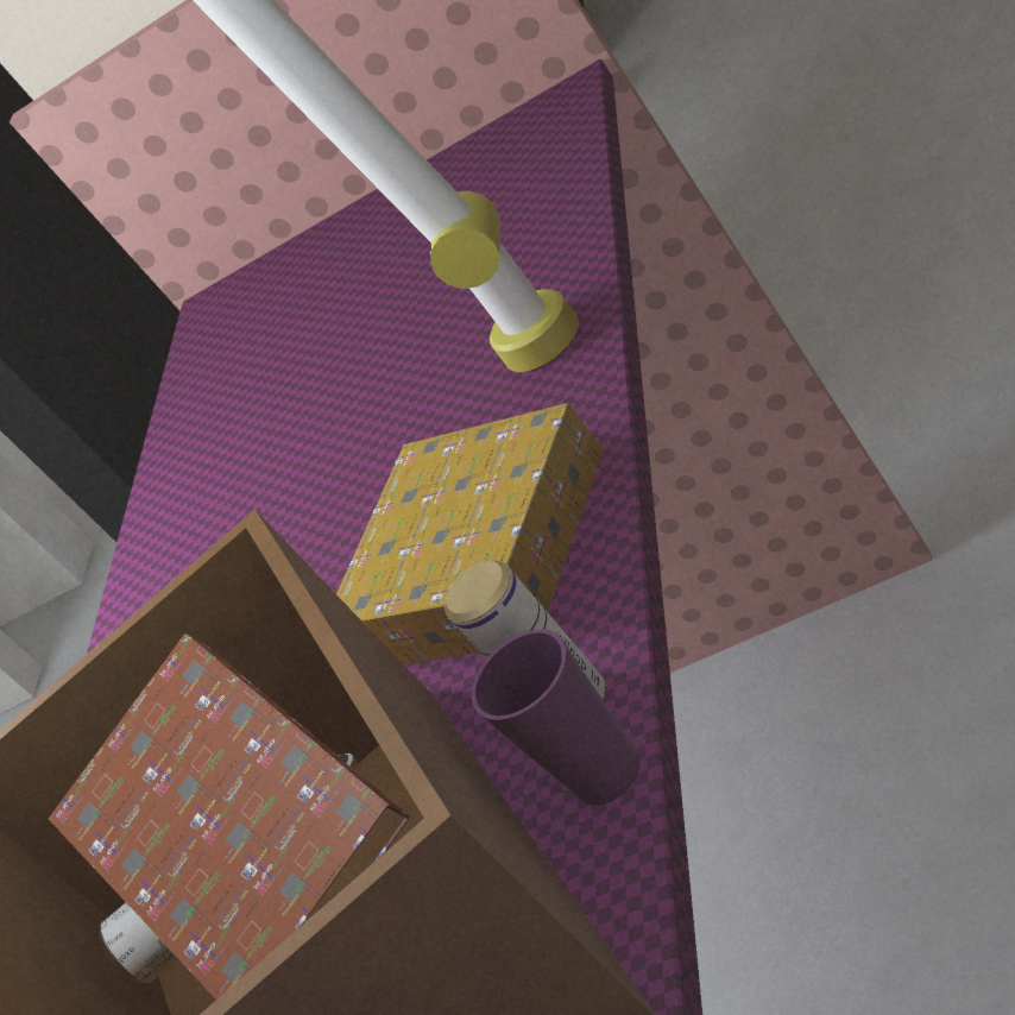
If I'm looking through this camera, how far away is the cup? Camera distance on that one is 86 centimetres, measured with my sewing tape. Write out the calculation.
Depth = 86.0 cm (as stated)
There's nothing to calculate: the depth is 86.0 cm.
